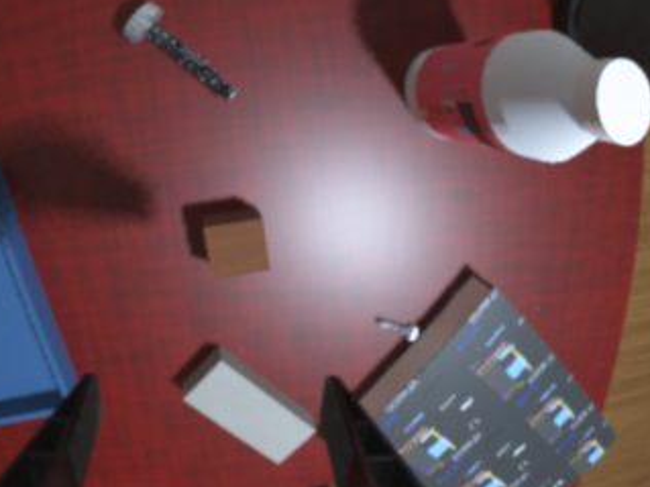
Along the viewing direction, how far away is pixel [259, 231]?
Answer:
~26.8 centimeters
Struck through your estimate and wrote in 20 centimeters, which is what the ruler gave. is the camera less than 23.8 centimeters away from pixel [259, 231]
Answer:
yes
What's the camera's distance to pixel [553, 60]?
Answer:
~13.5 centimeters
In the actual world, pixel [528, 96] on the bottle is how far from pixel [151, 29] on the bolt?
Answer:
~13.6 centimeters
